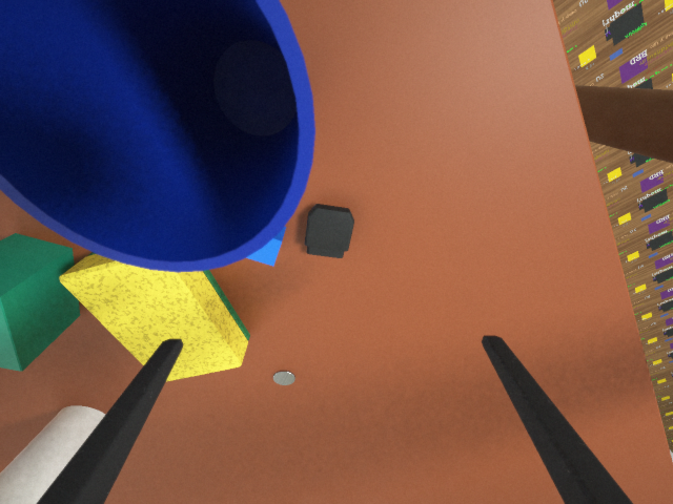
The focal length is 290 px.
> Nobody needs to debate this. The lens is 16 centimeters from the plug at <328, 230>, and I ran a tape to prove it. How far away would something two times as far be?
32 centimeters
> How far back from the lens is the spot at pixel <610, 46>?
60 centimeters
